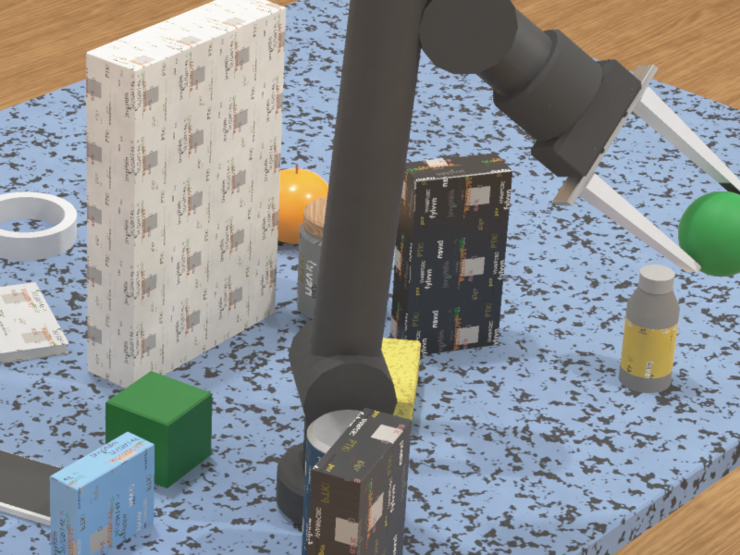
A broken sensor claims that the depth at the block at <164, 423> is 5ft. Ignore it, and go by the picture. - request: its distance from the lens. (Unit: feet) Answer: The depth is 6.2ft.
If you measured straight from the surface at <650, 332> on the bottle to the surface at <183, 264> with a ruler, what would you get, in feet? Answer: I get 1.3ft.
